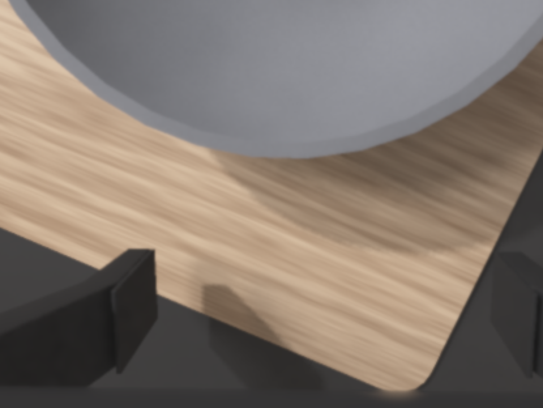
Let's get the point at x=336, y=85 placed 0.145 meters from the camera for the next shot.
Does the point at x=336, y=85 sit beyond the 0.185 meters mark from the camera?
No
